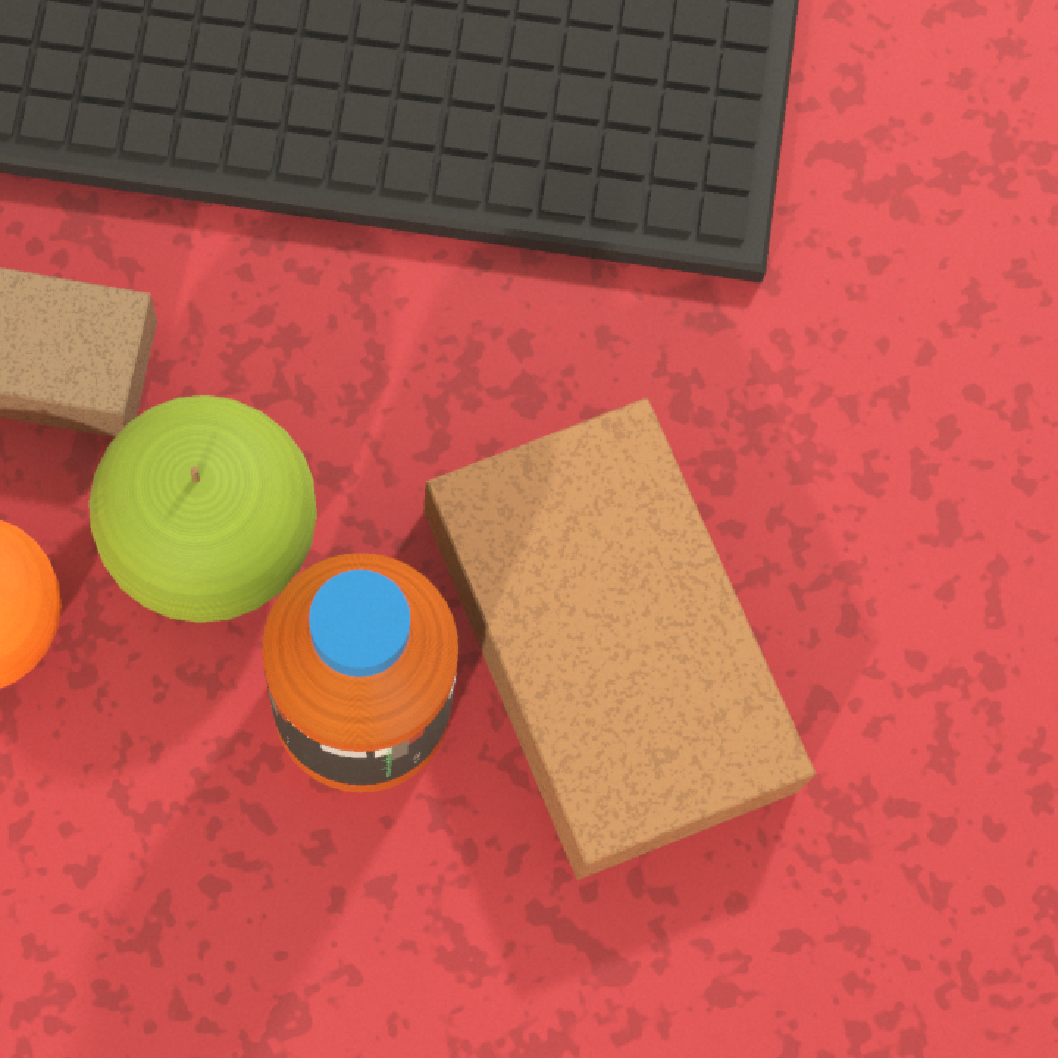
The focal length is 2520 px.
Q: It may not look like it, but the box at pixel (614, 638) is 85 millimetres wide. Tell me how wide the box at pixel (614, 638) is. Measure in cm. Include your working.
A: Real size: about 8.5 cm (as stated)
There's nothing to calculate: the width is 8.5 cm.
